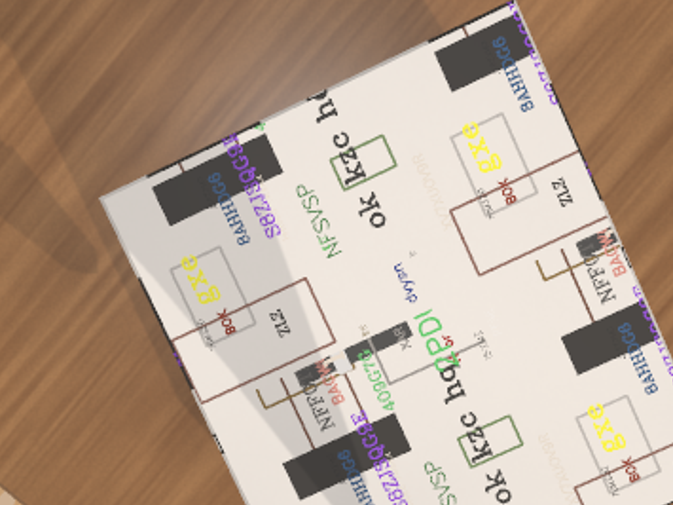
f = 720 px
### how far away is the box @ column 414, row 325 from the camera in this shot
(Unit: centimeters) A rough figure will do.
13

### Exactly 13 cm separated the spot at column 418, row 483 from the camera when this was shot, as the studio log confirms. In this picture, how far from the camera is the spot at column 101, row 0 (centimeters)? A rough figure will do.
17

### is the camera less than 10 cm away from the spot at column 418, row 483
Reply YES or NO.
NO

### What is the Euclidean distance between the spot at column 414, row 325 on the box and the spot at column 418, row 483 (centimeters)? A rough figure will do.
3

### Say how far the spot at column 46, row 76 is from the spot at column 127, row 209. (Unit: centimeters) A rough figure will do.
6

